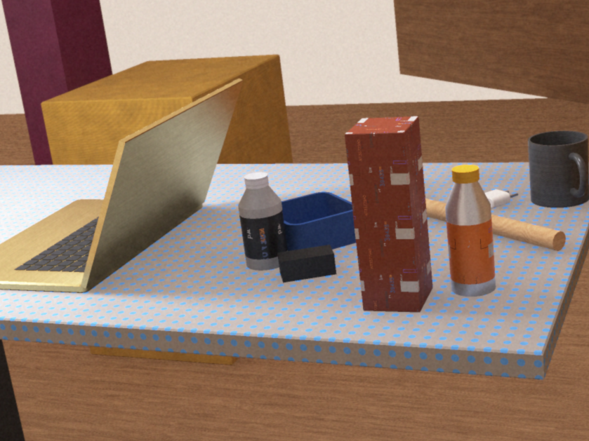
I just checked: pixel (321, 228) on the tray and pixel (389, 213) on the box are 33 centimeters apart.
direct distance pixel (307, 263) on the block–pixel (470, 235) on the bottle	30 centimeters
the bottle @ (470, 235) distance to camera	149 centimeters
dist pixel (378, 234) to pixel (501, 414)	202 centimeters
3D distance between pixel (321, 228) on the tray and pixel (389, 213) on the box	33 centimeters
